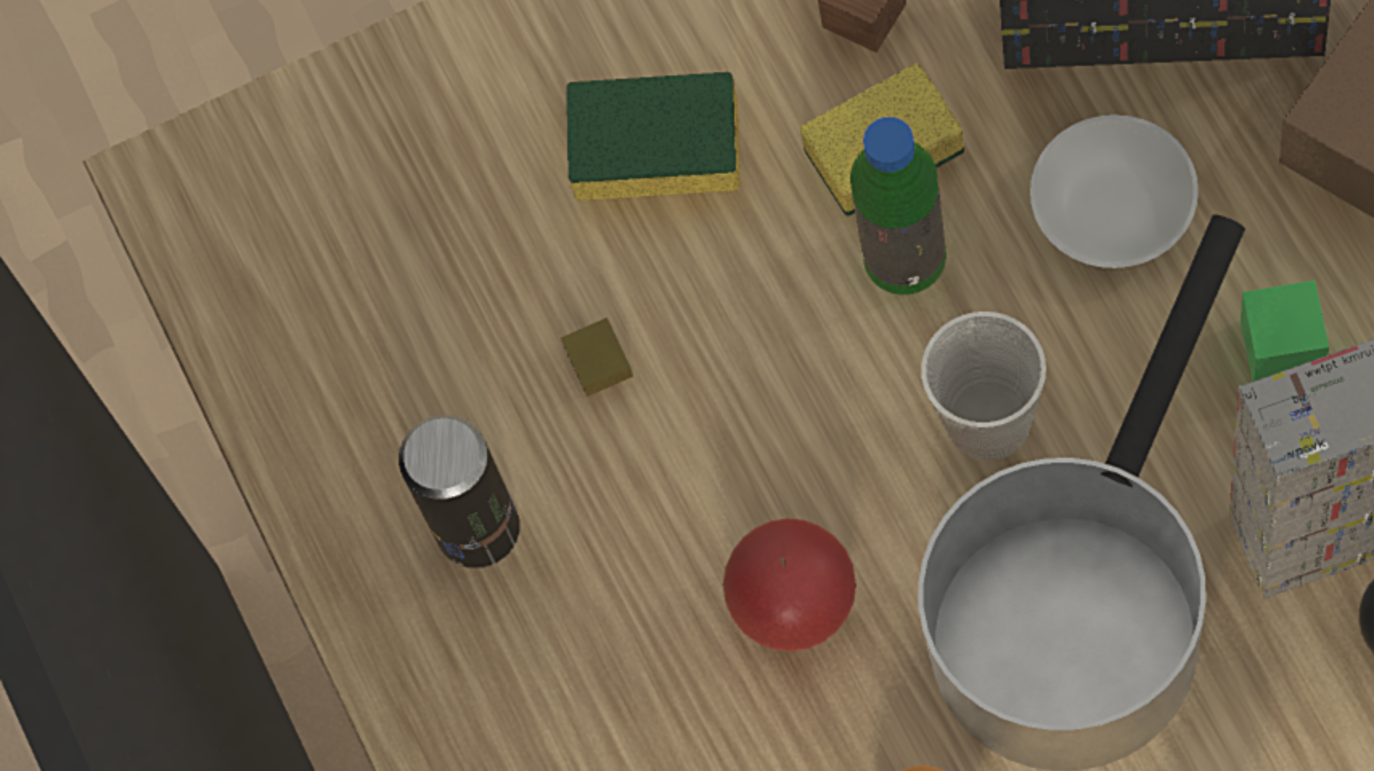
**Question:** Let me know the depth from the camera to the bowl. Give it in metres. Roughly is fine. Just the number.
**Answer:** 2.4

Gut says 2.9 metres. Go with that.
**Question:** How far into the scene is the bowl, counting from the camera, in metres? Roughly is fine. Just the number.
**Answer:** 2.4

